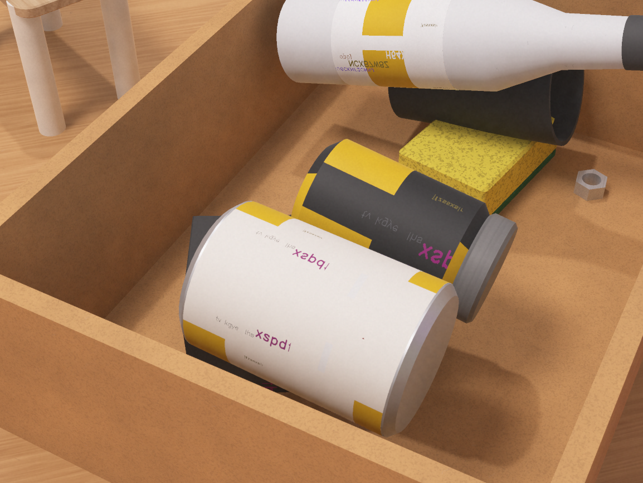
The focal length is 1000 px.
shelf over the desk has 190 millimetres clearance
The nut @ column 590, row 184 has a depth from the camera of 674 millimetres.
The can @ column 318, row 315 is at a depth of 421 millimetres.
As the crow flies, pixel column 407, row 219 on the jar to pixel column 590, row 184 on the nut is 237 millimetres.
